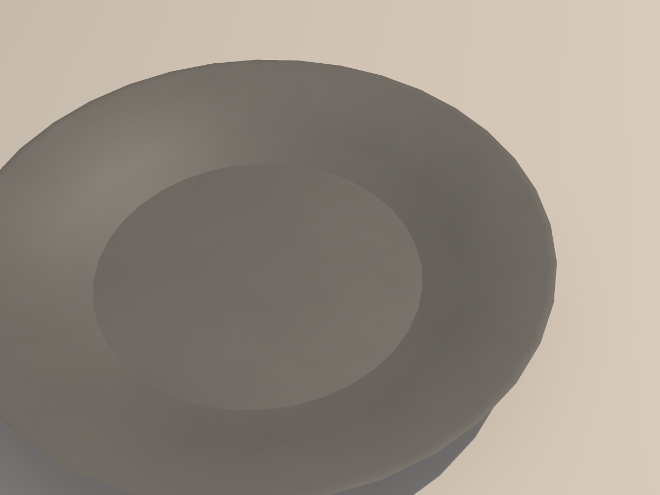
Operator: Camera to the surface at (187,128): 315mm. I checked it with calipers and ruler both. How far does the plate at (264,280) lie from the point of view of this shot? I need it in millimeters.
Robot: 278mm
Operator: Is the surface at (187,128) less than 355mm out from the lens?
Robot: yes
